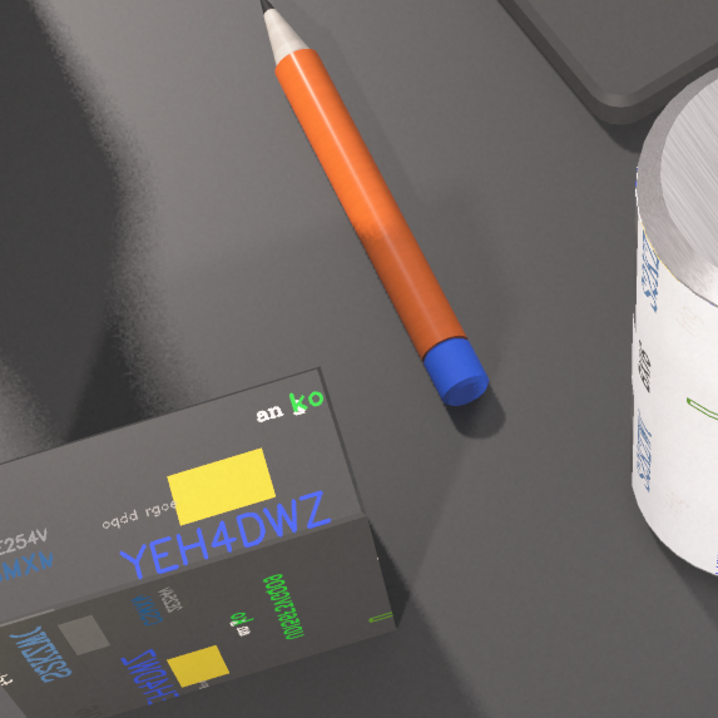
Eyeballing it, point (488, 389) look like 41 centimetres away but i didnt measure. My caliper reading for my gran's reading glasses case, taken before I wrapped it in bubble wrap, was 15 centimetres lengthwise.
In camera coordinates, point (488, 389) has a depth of 53 centimetres.
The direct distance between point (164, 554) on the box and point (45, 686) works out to 5 centimetres.
